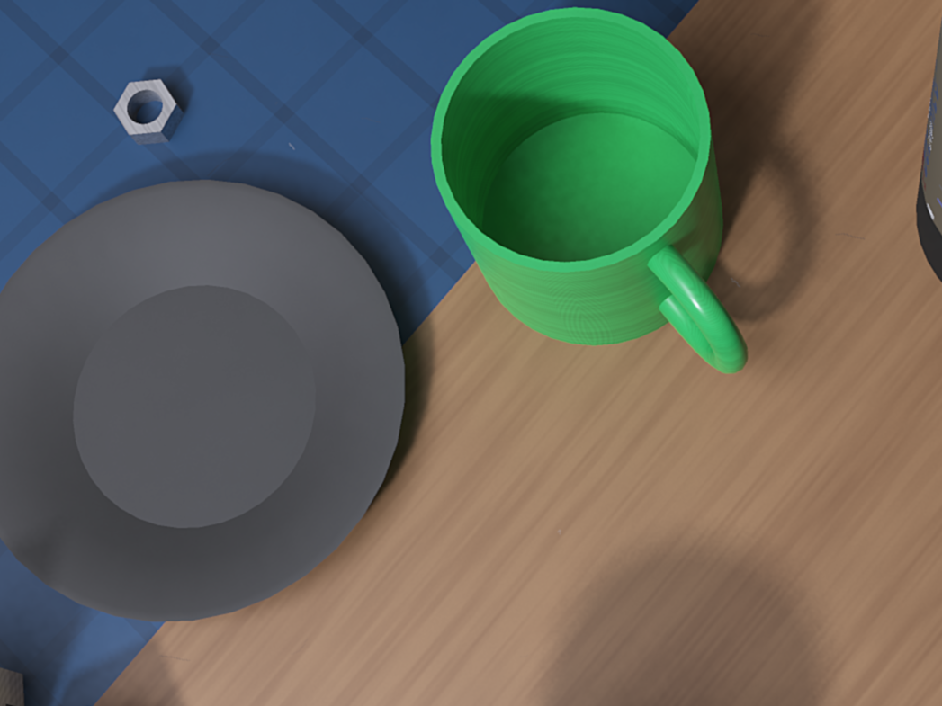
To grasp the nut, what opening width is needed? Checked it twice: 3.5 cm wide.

3.5 cm

